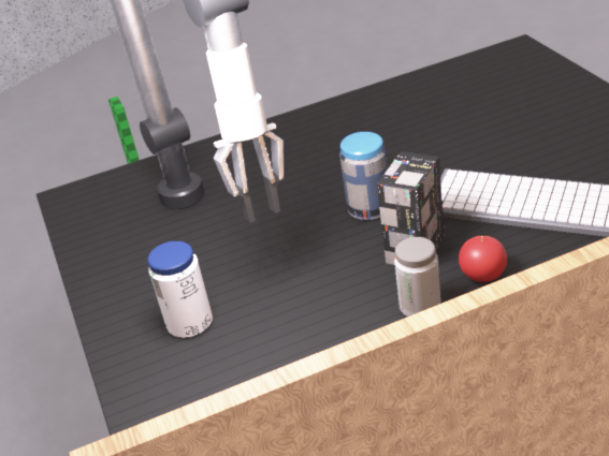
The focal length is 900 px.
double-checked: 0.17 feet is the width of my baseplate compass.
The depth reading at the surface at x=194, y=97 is 13 feet.
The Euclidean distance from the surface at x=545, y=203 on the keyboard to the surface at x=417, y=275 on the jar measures 1.1 feet.
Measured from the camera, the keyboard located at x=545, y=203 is 4.9 feet away.
